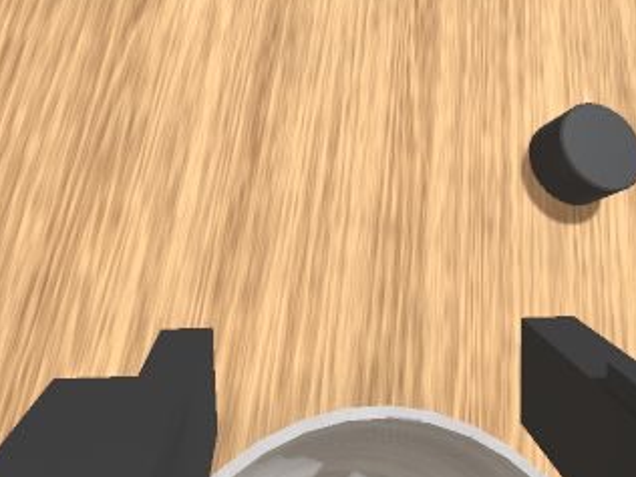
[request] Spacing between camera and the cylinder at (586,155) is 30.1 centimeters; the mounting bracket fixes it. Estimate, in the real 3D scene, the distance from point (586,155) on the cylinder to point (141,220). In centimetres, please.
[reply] 21.1 centimeters
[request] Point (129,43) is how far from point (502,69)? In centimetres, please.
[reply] I get 19.8 centimeters.
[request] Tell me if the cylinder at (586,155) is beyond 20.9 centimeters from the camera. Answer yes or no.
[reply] yes
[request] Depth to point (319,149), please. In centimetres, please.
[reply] 28.8 centimeters from the camera.
